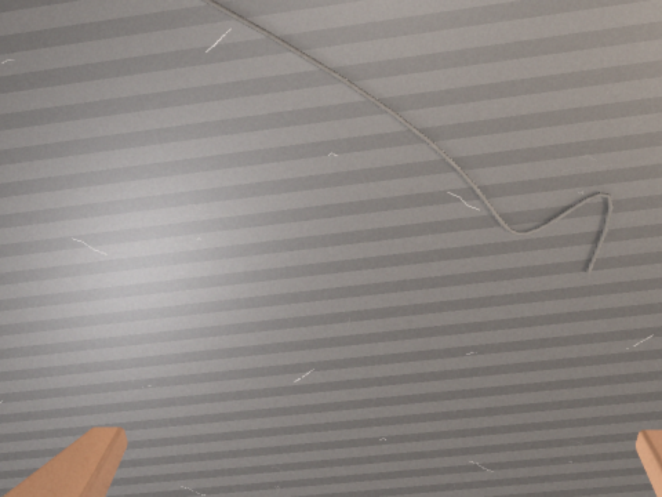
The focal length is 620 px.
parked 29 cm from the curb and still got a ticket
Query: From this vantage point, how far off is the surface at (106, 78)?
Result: 37.2 cm.
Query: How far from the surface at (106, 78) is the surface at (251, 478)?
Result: 35.6 cm.
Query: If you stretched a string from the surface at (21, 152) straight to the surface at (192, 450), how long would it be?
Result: 27.9 cm.
